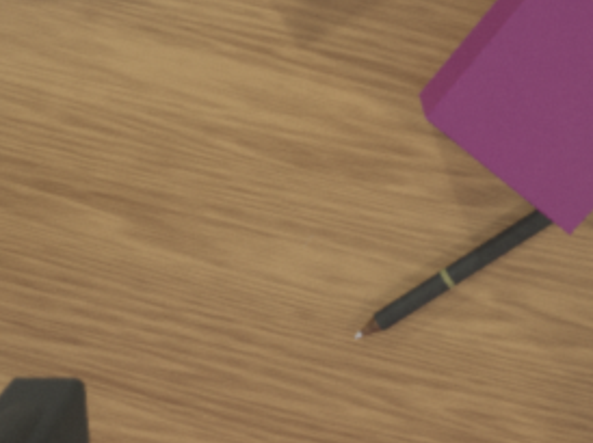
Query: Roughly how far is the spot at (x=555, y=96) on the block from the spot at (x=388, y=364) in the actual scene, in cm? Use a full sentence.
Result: The straight-line distance between the spot at (x=555, y=96) on the block and the spot at (x=388, y=364) is 12.4 cm.
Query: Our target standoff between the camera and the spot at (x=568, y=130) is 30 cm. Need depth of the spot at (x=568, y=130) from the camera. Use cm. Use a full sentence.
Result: The spot at (x=568, y=130) has a depth from the camera of 20.9 cm.
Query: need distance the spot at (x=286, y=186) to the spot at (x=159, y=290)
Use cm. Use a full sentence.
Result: The direct distance between the spot at (x=286, y=186) and the spot at (x=159, y=290) works out to 6.1 cm.
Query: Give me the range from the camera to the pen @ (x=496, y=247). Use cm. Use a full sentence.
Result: In camera coordinates, the pen @ (x=496, y=247) has a depth of 26.7 cm.
